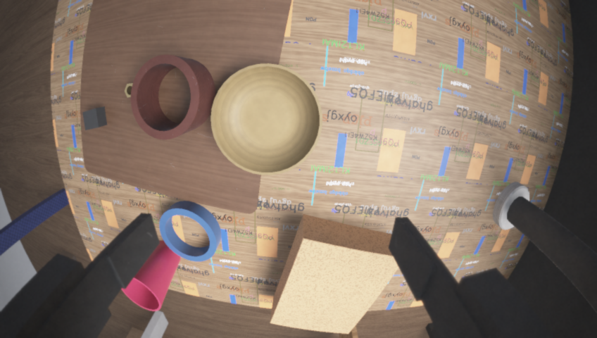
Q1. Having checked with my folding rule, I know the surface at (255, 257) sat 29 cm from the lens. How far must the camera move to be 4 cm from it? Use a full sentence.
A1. Going by the figure you gave, it's 25 cm.

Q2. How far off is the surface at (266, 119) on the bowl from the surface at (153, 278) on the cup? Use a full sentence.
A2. In the real scene, the surface at (153, 278) on the cup and the surface at (266, 119) on the bowl are separated by 23 cm, point to point.

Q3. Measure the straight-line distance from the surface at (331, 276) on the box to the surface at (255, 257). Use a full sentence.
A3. A string stretched from the surface at (331, 276) on the box to the surface at (255, 257) would measure 10.7 cm.

